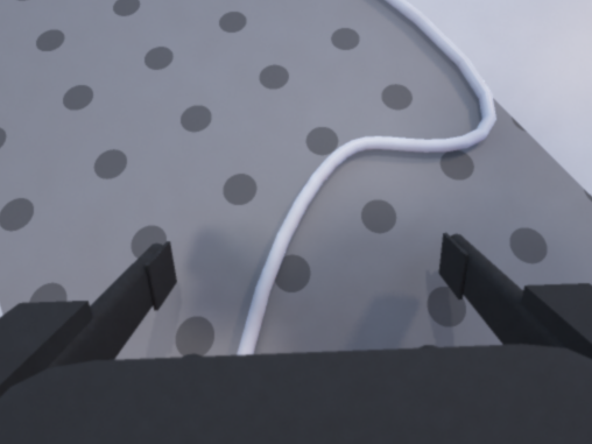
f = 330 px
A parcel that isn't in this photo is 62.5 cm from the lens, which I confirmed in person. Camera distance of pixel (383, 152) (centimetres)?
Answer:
Around 14.9 cm
